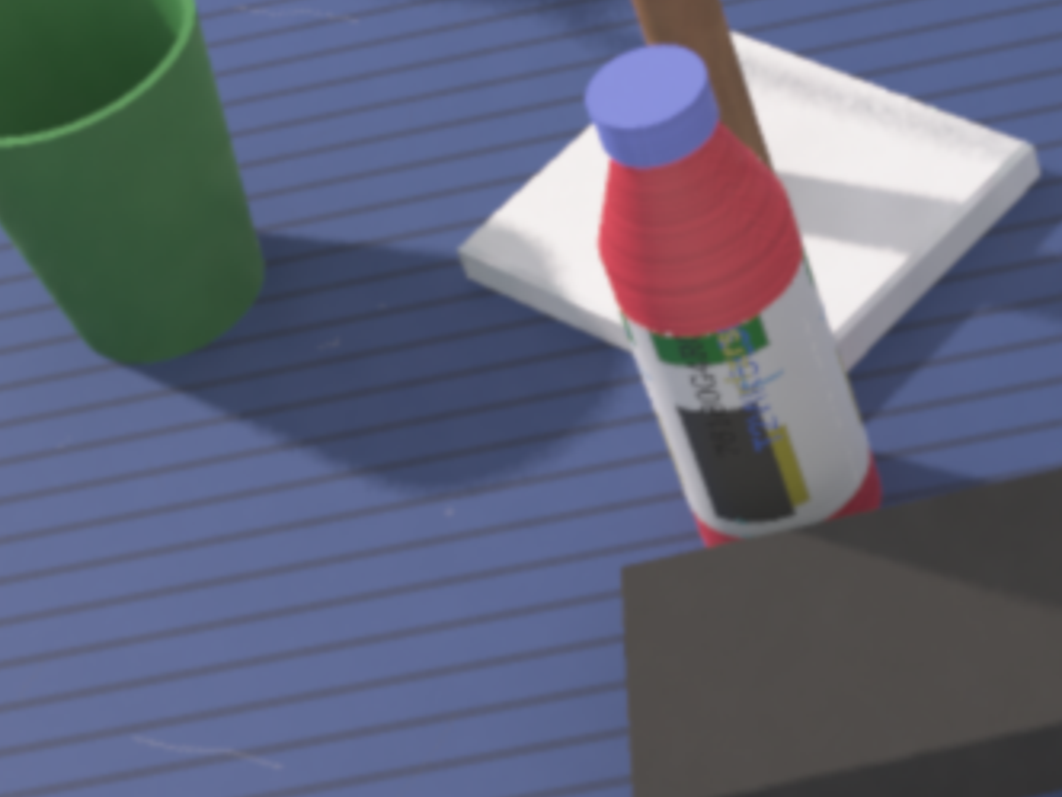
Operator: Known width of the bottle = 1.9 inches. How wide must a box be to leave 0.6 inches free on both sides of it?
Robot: 3.1 inches
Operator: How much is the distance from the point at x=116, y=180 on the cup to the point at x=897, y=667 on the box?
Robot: approx. 11.2 inches
